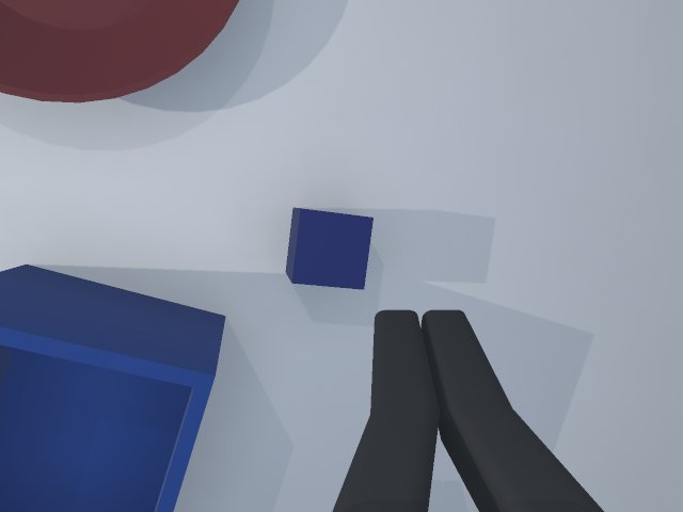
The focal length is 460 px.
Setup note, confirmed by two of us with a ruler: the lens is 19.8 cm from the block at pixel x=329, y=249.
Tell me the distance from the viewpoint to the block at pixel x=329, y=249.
19.8 cm
